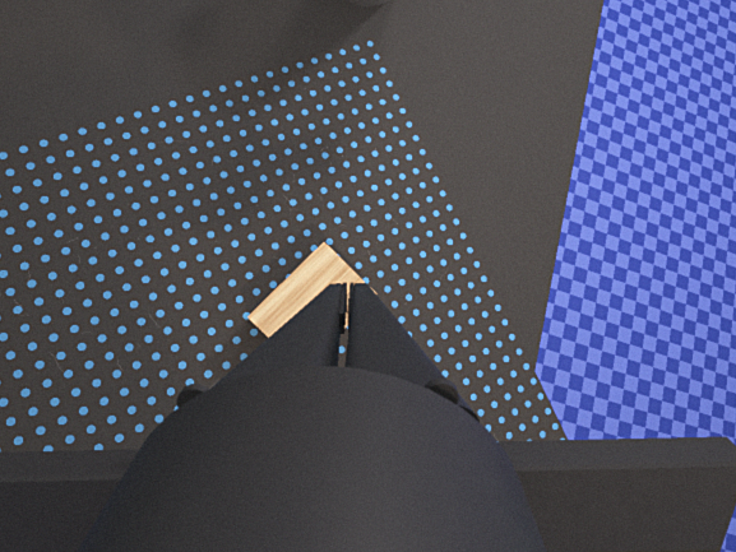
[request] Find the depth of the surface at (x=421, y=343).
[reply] Its depth is about 30 cm.
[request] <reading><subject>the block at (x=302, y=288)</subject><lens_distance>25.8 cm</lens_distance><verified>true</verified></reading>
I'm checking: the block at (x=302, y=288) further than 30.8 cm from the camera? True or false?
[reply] False
